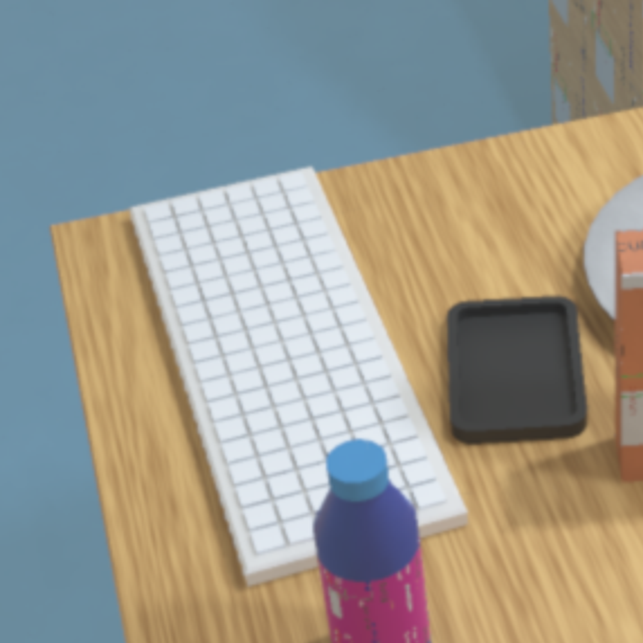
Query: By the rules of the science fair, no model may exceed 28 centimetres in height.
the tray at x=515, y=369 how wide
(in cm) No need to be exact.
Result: 8 centimetres
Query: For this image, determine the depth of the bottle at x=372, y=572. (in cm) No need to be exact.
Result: 91 centimetres
